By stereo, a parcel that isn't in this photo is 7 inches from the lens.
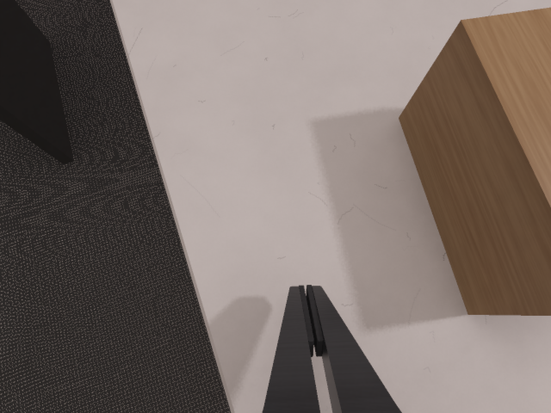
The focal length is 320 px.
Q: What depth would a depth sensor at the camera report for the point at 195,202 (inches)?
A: The camera is 7 inches from the point at 195,202.
